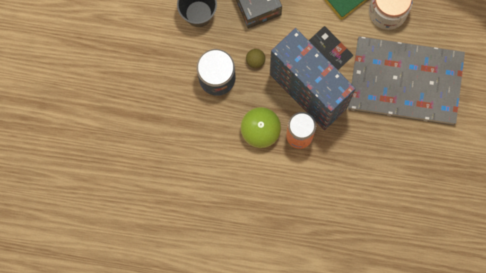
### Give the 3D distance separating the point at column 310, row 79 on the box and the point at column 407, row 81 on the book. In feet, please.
1 ft

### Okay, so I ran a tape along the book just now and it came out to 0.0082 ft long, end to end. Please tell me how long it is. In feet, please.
0.0082 ft can't be right. It looks like about 0.7 ft.

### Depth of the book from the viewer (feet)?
8.1 ft

